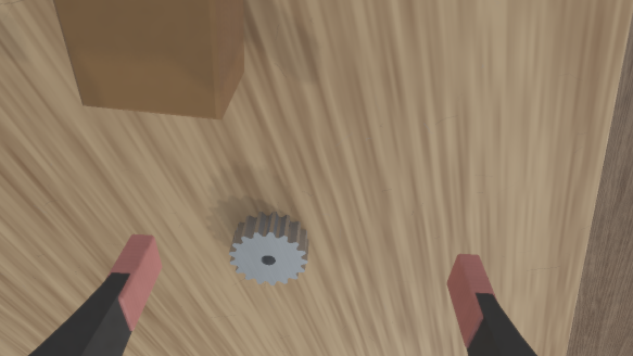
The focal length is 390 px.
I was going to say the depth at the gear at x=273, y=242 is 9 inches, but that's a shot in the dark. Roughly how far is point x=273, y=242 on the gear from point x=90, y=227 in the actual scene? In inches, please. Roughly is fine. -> 4 inches
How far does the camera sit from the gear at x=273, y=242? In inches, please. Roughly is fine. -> 8 inches
